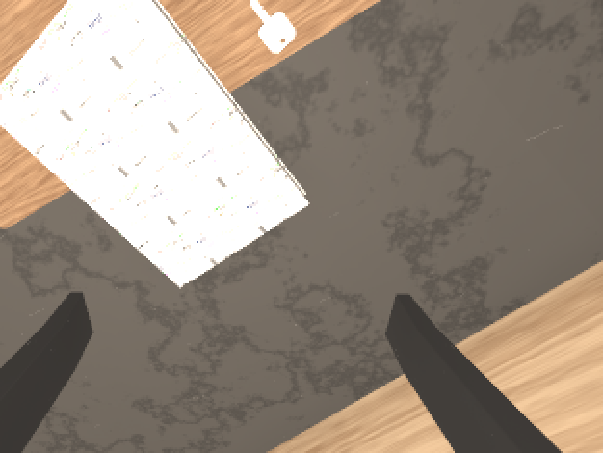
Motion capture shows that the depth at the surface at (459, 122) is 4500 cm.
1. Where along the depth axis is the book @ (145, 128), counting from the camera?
roughly 28 cm
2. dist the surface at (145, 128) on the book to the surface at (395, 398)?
roughly 44.2 cm
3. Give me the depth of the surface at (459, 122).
4500 cm can't be right. It looks like about 34.5 cm.
